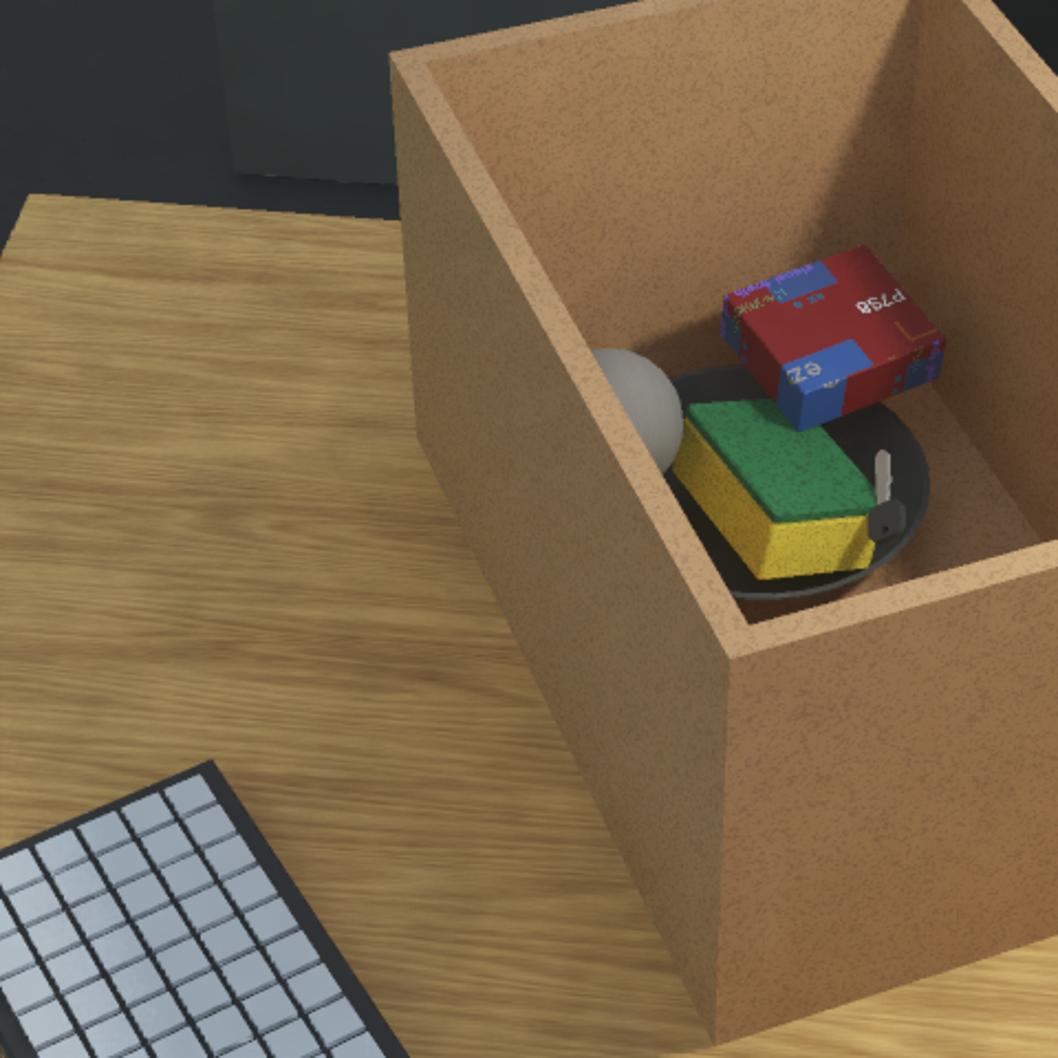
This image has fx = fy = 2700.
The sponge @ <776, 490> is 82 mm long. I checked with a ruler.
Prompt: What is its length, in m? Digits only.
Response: 0.082

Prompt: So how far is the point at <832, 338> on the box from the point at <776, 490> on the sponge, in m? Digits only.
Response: 0.074

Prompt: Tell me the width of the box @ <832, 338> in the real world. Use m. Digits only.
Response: 0.069

